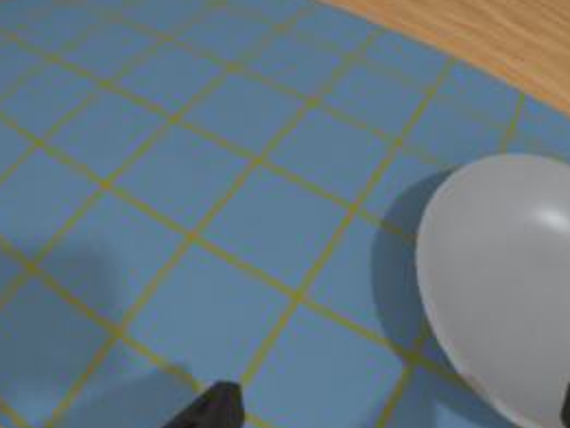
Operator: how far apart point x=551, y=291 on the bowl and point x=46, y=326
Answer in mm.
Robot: approximately 198 millimeters
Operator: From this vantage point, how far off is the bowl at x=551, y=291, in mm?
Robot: approximately 182 millimeters
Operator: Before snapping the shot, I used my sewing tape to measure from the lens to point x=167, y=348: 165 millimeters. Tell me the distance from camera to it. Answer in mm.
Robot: 165 millimeters
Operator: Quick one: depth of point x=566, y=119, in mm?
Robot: approximately 256 millimeters
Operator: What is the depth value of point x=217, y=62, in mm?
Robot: approximately 255 millimeters
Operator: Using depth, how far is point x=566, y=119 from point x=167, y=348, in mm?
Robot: approximately 248 millimeters
